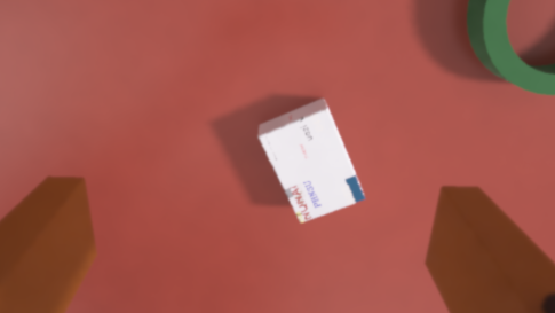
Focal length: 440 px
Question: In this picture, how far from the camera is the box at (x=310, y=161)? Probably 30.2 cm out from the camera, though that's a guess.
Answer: About 29.5 cm.

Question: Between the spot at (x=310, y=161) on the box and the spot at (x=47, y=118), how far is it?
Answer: About 18.9 cm.

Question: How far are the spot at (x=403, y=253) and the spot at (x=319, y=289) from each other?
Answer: 7.3 cm

